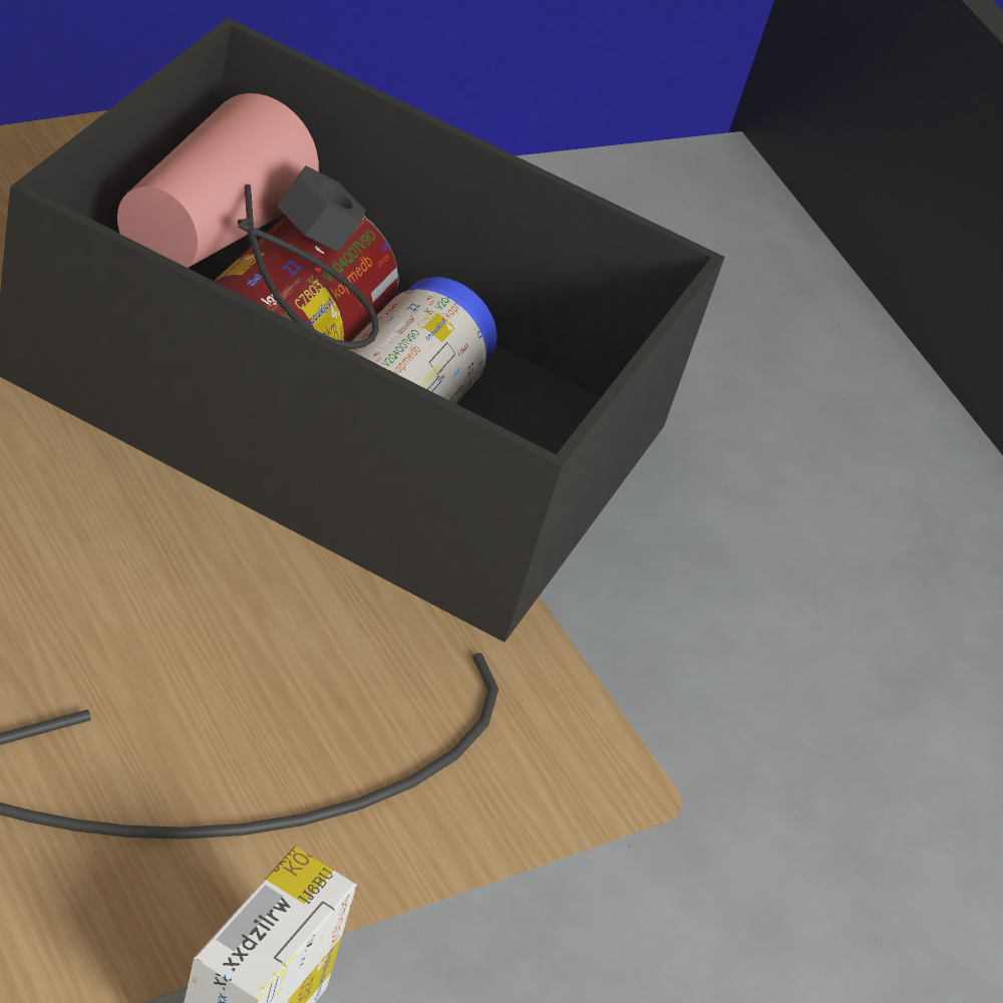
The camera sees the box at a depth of 91.5 centimetres.
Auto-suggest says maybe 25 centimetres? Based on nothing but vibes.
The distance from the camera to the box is 91.5 centimetres.
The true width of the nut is 3.9 centimetres.
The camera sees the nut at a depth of 119.3 centimetres.
